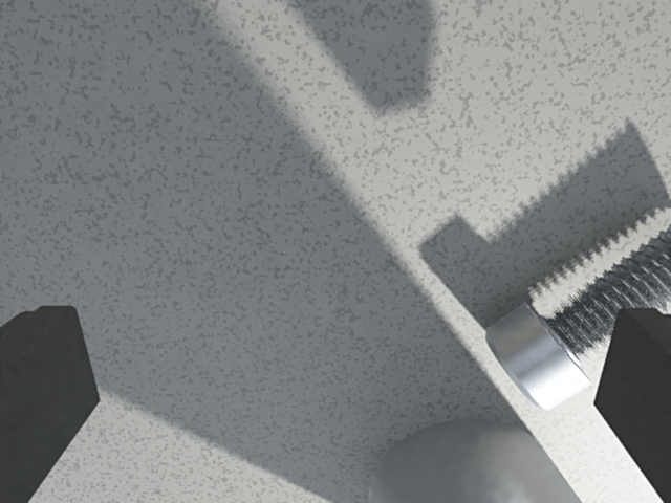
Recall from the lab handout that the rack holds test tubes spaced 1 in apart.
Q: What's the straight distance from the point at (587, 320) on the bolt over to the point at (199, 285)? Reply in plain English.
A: I'd say 3.9 in.
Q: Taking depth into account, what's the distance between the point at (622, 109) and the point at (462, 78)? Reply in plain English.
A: That's roughly 1.5 in.
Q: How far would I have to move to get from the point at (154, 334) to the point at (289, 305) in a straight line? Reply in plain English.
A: Just about 1.6 in.
